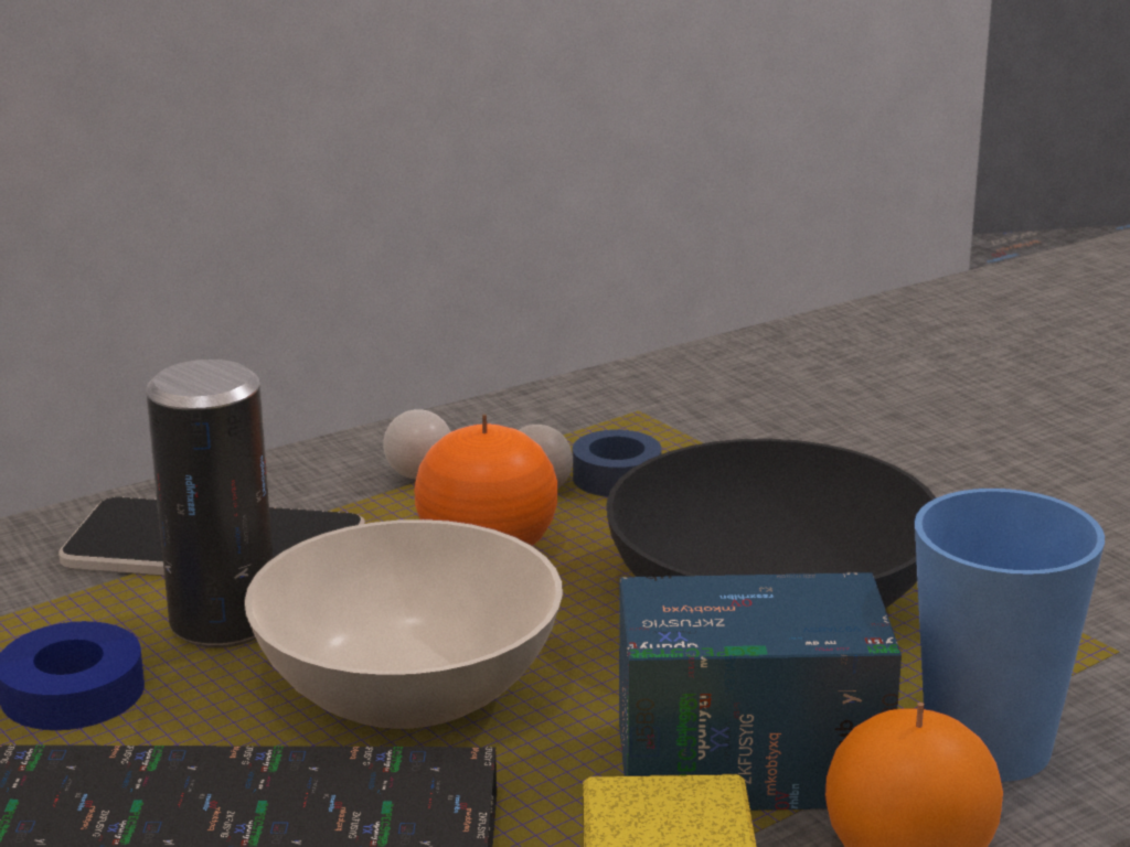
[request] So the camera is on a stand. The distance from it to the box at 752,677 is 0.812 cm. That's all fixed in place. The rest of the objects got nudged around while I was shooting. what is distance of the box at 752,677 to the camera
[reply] Roughly 0.812 m. The 0.812 cm figure must have the wrong number or unit.
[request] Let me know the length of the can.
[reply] 0.14 m.
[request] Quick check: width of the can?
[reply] 0.052 m.
